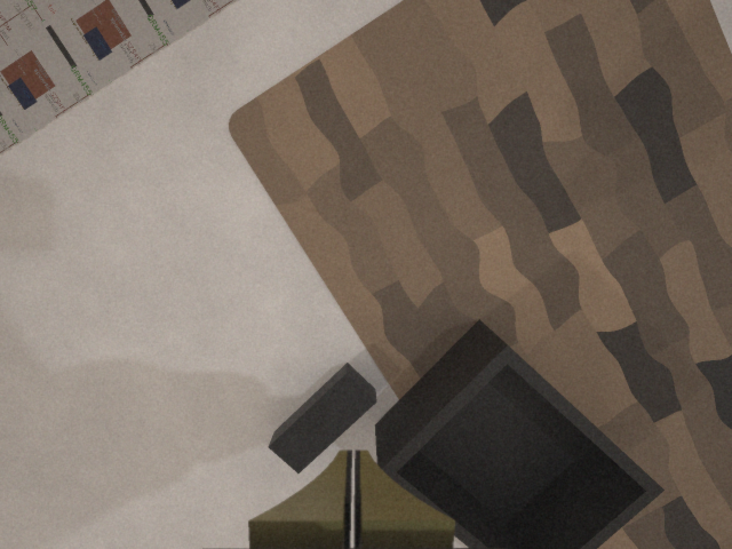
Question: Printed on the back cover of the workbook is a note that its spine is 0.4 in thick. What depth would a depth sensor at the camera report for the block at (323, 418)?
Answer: About 9.1 in.

